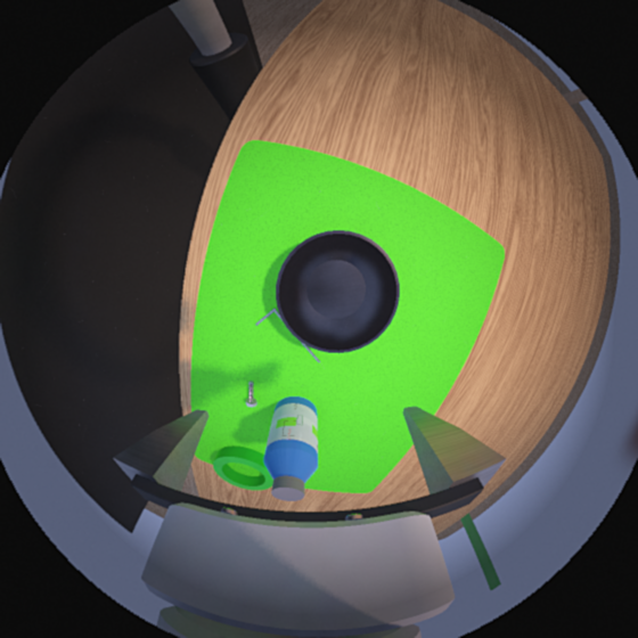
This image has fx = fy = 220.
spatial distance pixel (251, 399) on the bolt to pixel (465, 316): 29 centimetres.
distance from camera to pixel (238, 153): 17.5 centimetres.
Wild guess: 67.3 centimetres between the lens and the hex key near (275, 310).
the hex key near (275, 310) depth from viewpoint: 22.3 centimetres.
